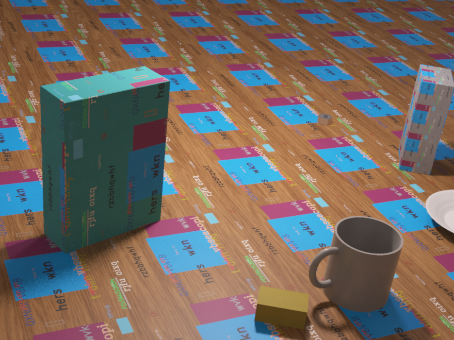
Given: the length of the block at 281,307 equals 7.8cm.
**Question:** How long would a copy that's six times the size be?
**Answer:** 46.8cm.

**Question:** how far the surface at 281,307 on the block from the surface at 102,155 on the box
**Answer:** About 37.8cm.

